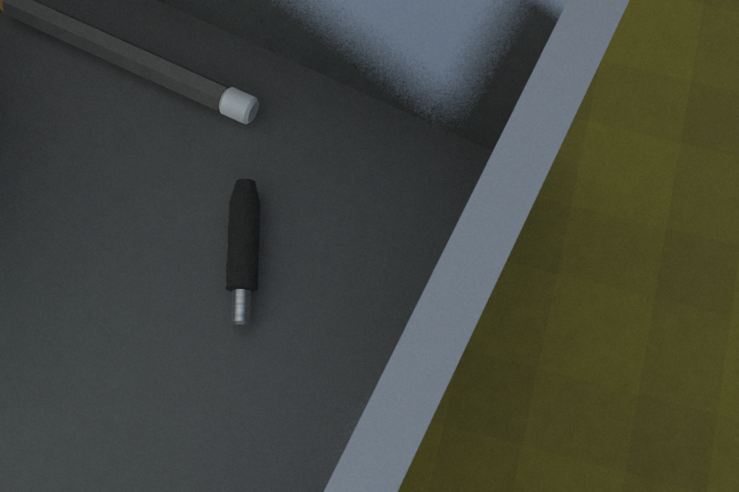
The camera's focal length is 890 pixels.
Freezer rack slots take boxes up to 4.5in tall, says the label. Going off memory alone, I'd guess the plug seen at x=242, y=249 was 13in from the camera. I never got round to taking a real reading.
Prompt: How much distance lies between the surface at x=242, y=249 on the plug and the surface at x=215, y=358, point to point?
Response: Around 1.3in.

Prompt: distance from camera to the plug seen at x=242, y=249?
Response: I'd estimate 10.1in.

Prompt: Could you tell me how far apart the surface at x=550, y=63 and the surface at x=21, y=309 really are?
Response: 7in

